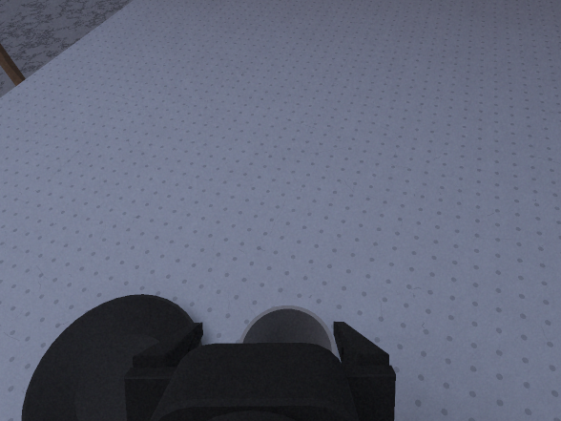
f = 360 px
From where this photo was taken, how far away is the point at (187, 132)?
58.6 cm
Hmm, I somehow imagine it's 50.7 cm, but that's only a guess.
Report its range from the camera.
58.6 cm
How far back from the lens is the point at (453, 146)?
50.7 cm
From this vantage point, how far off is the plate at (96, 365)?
36.3 cm
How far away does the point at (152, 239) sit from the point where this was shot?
45.8 cm
